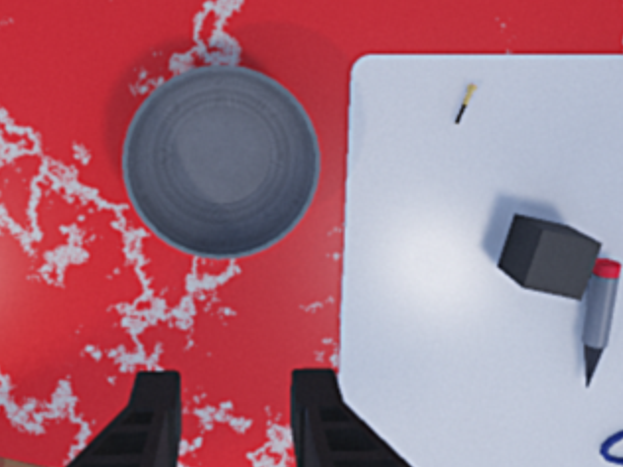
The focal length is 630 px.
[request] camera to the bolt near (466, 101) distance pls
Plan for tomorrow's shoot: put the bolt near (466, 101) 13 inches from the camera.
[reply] ~16.4 inches
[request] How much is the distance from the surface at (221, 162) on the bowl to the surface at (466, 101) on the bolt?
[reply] ~6.4 inches
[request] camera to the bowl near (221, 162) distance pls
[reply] ~16.1 inches
